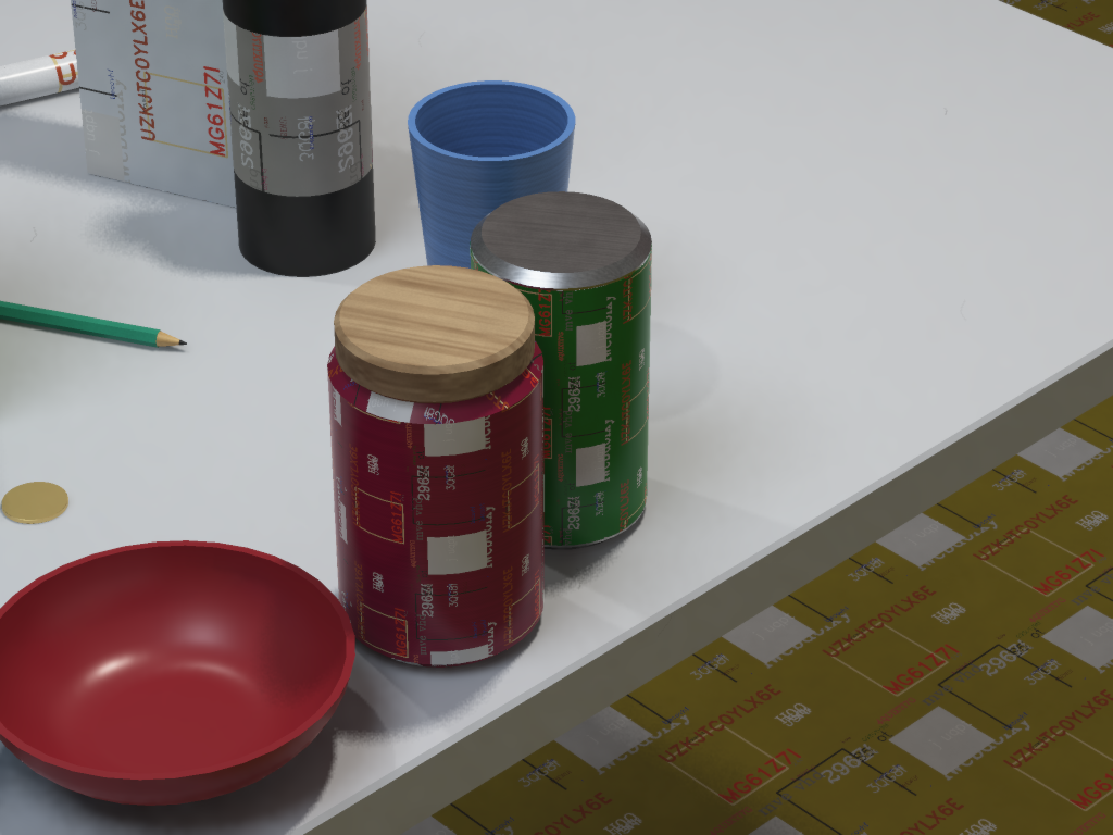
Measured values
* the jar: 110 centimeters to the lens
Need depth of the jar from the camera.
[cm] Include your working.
Distance from the camera = 110.0 cm (from the question)
No estimate is needed, so the answer is 110.0 cm.
